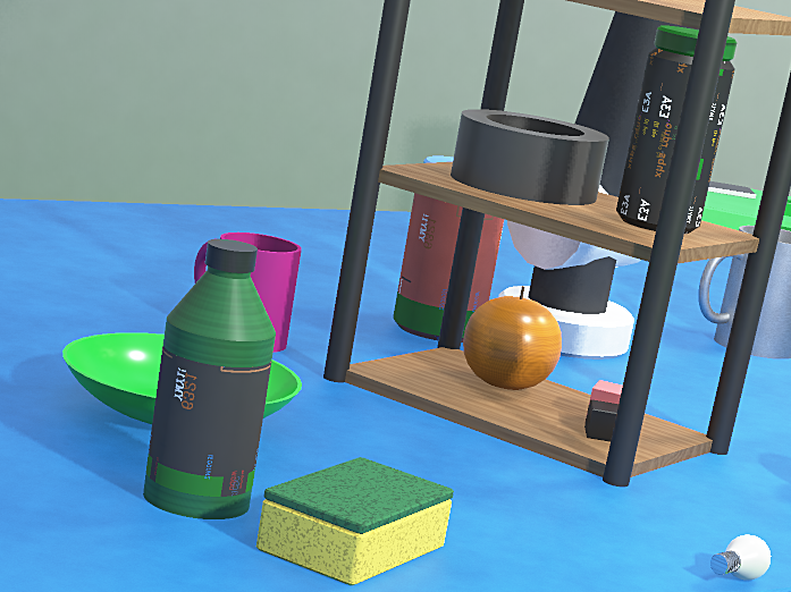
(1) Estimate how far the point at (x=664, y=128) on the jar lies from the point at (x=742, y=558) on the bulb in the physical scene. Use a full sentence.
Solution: Going straight from the point at (x=742, y=558) on the bulb to the point at (x=664, y=128) on the jar covers 34.1 centimeters.
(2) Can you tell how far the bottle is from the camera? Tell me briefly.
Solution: The depth of the bottle is 116.4 centimeters.
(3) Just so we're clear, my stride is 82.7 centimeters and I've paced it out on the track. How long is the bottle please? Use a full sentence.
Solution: The overall length of the bottle works out to 16.9 centimeters.
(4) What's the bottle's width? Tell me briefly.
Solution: Width-wise, the bottle comes in at 6.5 centimeters.
